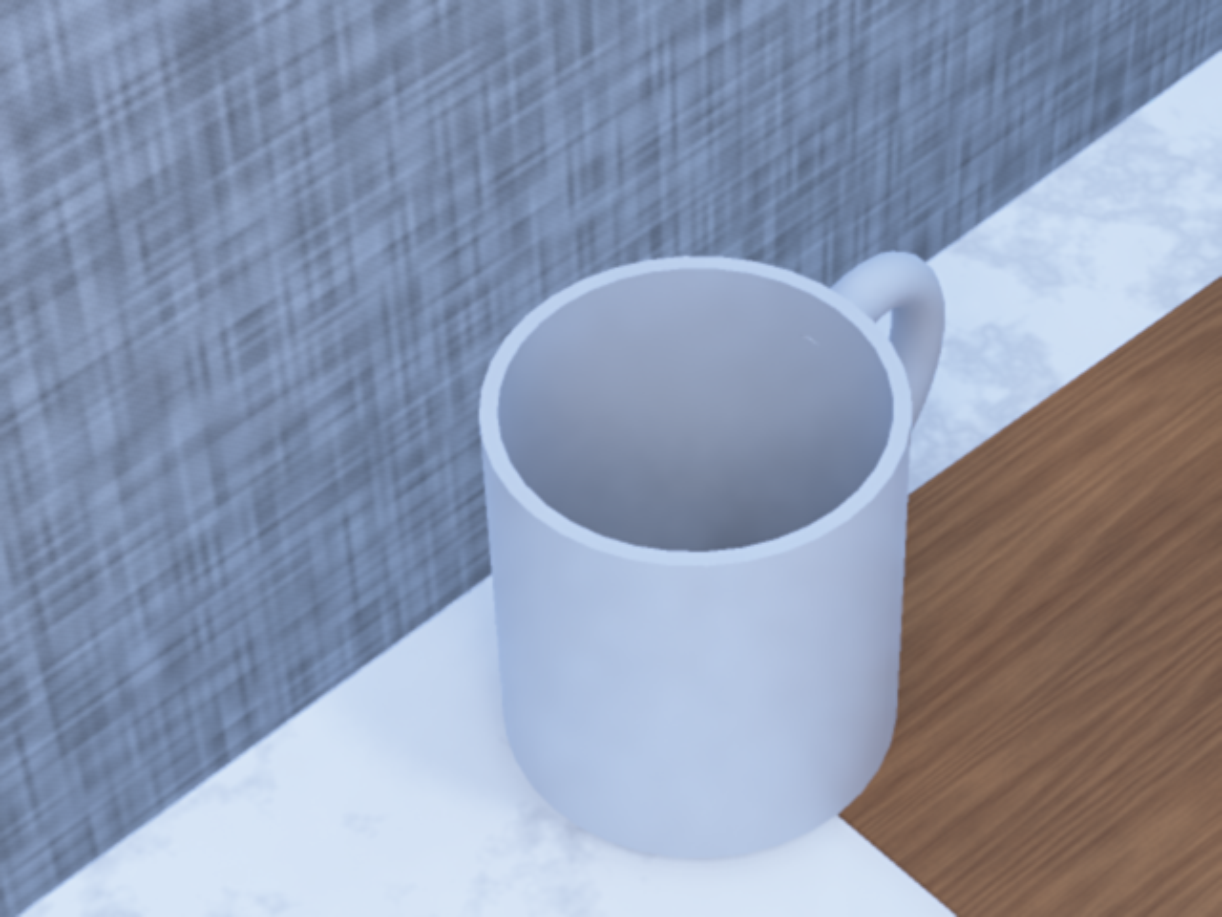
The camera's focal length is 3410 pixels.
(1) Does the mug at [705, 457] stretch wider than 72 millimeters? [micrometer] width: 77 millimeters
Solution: Yes.
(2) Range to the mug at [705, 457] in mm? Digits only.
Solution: 692
